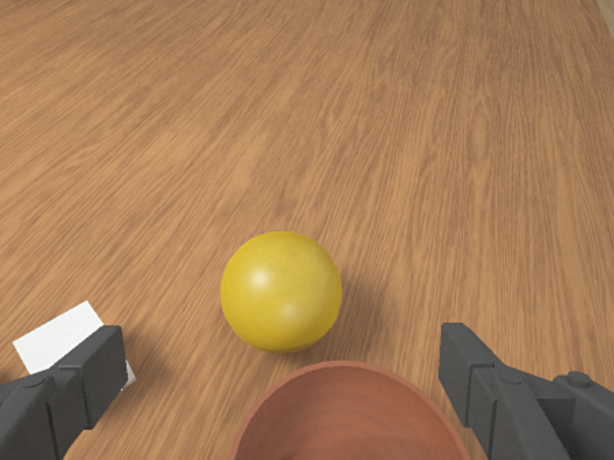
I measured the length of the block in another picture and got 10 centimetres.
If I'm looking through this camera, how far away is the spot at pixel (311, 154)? 39.9 centimetres
